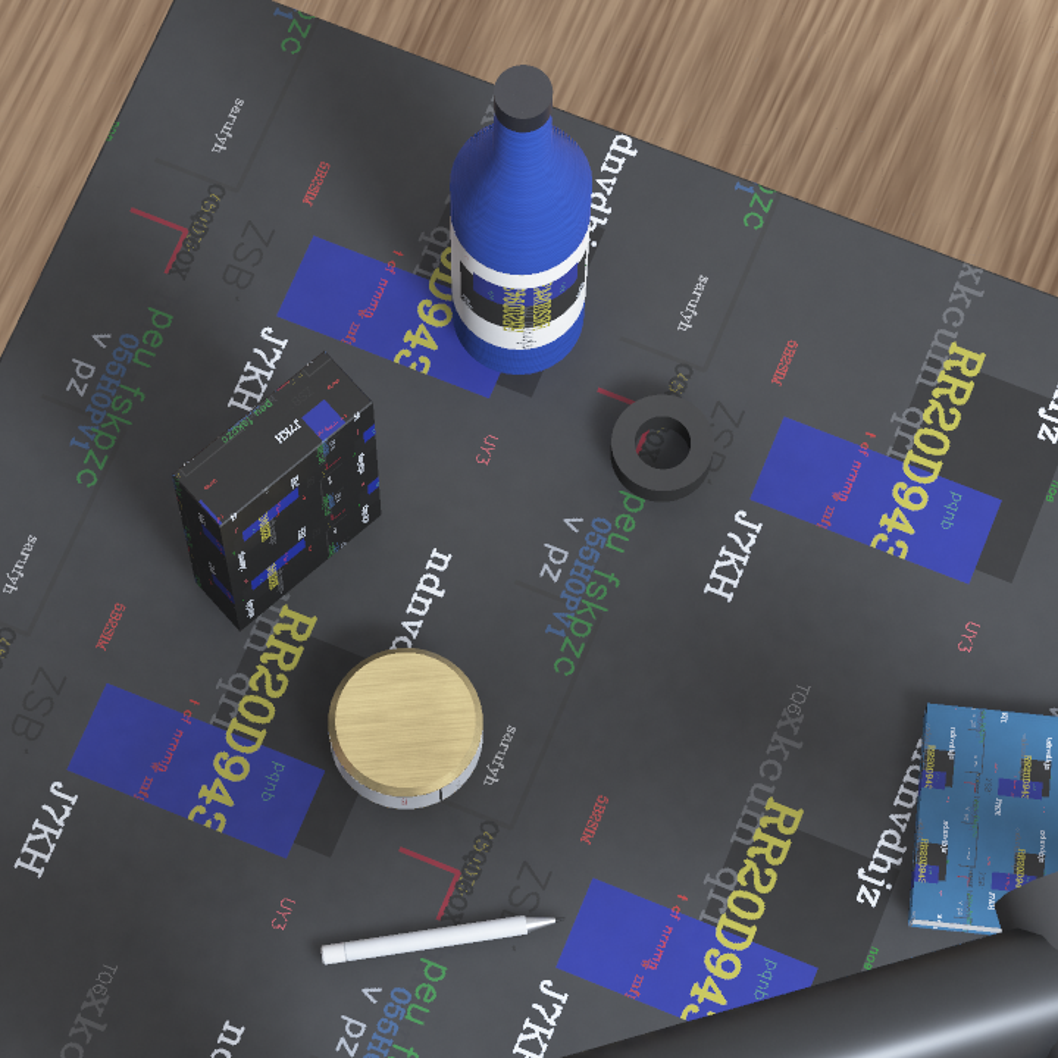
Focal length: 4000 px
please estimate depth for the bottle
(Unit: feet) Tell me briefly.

Estimated at 6.9 feet.

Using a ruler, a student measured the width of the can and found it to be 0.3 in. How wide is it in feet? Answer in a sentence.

About 0.3 feet, going by the photo. Is 0.3 in a typo?

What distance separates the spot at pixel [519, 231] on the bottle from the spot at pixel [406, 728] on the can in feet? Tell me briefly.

Looks like 0.9 feet.

